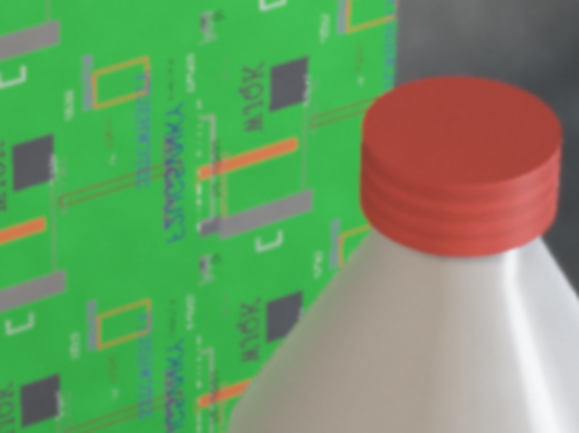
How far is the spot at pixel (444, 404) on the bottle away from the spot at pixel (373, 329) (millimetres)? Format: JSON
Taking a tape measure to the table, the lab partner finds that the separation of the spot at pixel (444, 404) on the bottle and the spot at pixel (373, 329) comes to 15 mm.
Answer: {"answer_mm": 15}
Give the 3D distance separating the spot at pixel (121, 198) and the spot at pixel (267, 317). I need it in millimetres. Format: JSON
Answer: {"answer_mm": 51}
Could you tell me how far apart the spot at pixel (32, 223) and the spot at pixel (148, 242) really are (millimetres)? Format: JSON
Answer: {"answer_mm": 28}
